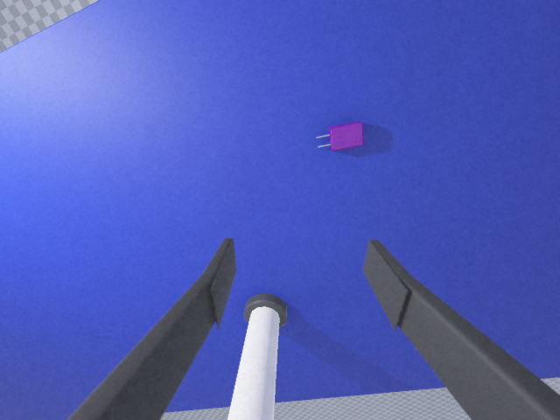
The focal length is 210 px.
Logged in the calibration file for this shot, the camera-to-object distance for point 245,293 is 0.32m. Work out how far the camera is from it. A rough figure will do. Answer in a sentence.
The z-distance from the camera to point 245,293 is 0.32m.
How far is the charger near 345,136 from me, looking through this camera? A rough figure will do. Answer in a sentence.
Measured from the camera, the charger near 345,136 is 0.21m away.
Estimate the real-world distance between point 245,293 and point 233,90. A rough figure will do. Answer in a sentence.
From point 245,293 to point 233,90 it is 0.27m.
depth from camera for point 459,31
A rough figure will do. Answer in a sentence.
The depth at point 459,31 is 0.18m.
